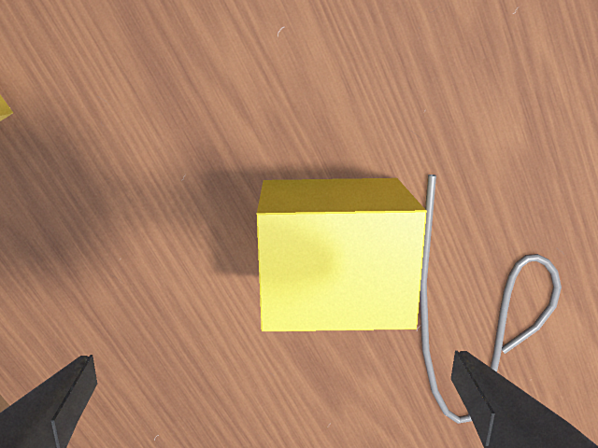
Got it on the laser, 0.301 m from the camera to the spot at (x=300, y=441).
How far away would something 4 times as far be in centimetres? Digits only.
120.4
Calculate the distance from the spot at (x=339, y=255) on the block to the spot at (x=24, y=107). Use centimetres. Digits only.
16.8
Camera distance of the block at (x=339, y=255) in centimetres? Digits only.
19.9
